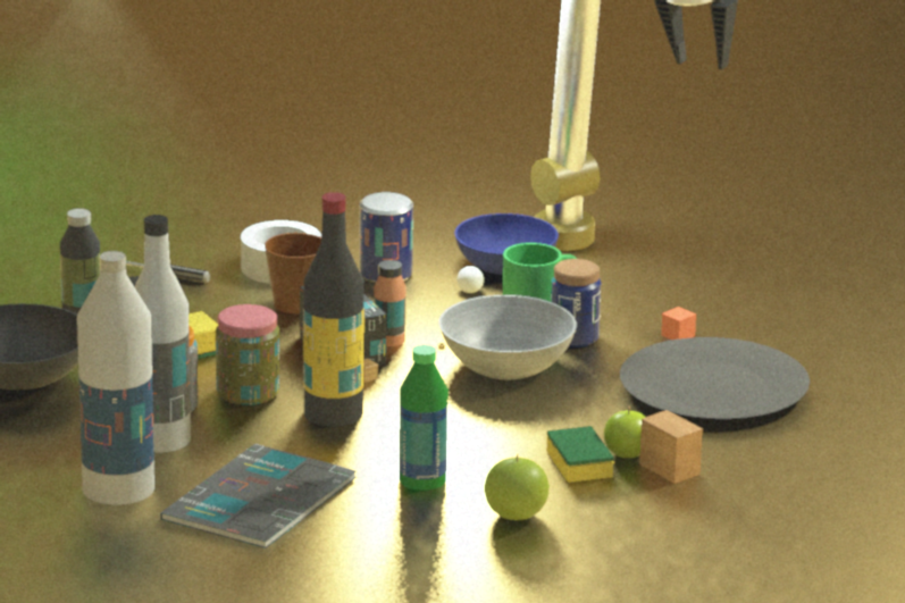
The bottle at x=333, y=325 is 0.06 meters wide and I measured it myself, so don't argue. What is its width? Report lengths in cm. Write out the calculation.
Physical size ≈ 6.0 cm (from the question)
There's nothing to calculate: the width is 6.0 cm.
